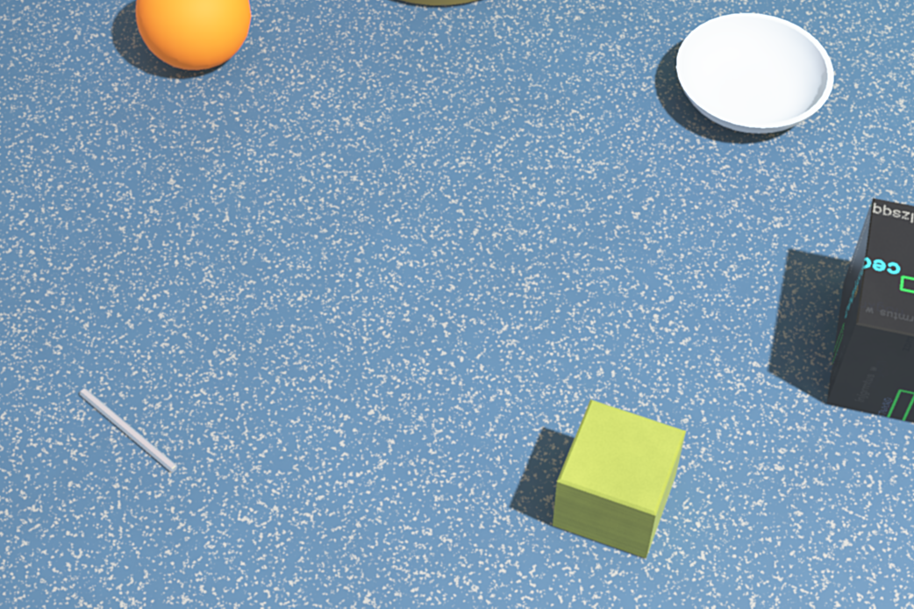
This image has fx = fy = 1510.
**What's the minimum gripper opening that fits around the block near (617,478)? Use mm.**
48 millimeters

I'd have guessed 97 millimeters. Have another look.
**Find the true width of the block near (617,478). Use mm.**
48 millimeters

